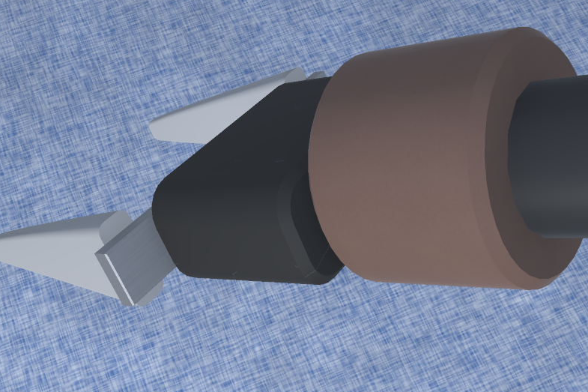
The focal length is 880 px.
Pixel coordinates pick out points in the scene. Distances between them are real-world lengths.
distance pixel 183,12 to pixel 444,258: 58.8cm
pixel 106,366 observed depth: 64.1cm
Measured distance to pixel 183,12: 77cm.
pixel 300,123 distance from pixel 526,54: 7.6cm
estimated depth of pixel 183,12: 77cm
